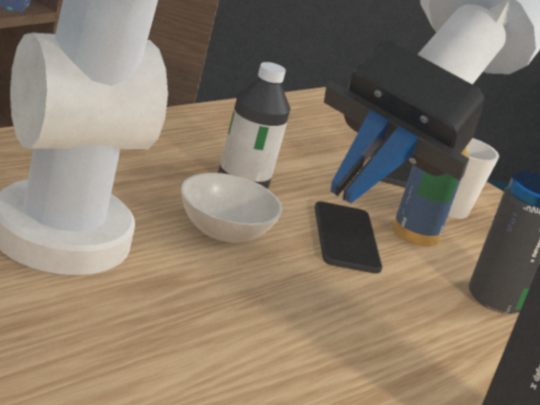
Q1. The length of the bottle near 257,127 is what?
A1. 0.141m.

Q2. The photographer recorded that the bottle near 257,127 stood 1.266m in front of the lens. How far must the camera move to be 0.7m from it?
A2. 0.566m.

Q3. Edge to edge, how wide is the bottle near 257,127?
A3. 0.064m.

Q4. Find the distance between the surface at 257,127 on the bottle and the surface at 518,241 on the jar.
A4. 0.33m.

